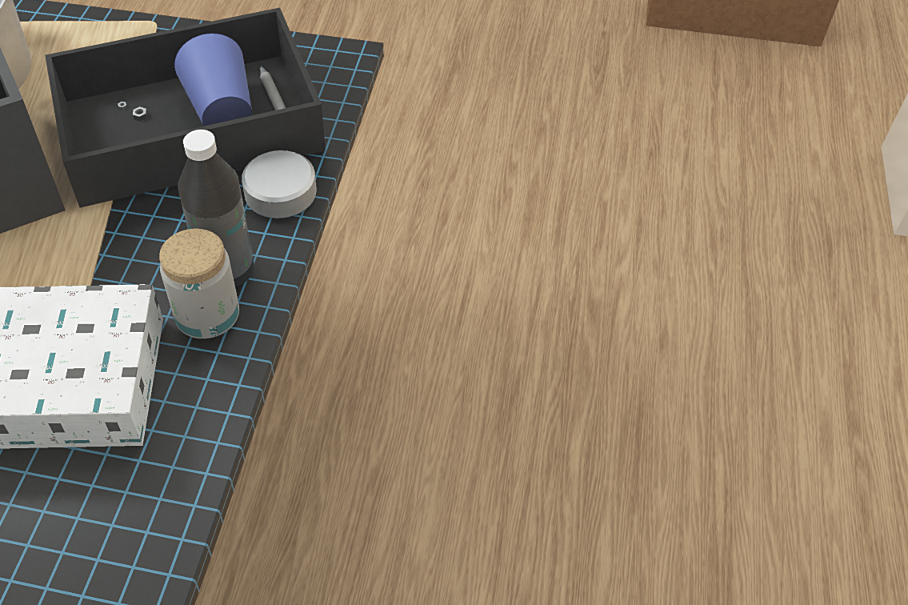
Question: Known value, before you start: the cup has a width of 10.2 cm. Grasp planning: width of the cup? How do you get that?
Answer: Actual size ≈ 10.2 cm (as stated)
No estimate is needed, so the answer is 10.2 cm.
